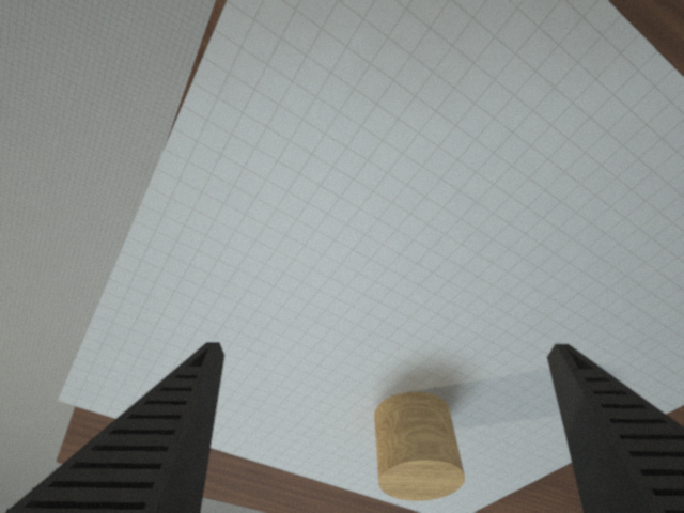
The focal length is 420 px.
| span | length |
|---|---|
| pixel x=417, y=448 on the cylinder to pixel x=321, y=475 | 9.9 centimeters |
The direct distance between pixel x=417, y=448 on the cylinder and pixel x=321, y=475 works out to 9.9 centimeters.
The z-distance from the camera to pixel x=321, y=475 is 25.6 centimeters.
